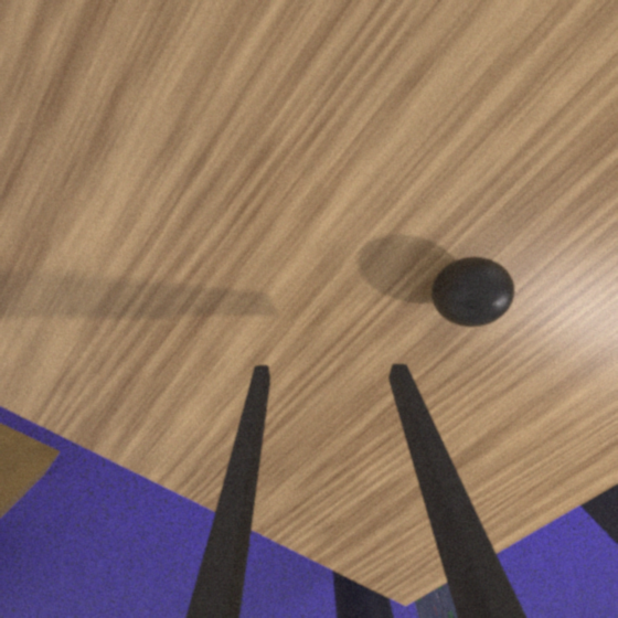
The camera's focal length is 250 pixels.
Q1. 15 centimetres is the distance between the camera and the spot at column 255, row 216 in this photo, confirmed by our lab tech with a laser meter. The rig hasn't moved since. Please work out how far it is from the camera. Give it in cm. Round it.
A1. 15 centimetres

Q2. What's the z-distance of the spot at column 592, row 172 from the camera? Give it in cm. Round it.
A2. 15 centimetres

